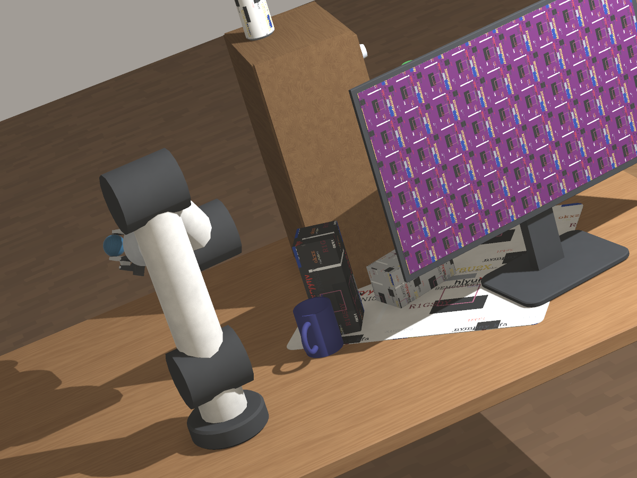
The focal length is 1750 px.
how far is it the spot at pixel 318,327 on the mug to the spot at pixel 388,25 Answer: Somewhere around 4.29 m.
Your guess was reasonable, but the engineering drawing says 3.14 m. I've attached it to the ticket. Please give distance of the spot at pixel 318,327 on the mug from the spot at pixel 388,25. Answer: According to the information above, 3.14 m.
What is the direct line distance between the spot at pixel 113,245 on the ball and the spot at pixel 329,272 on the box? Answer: 0.29 m
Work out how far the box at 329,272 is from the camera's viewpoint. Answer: 2.16 m from the camera.
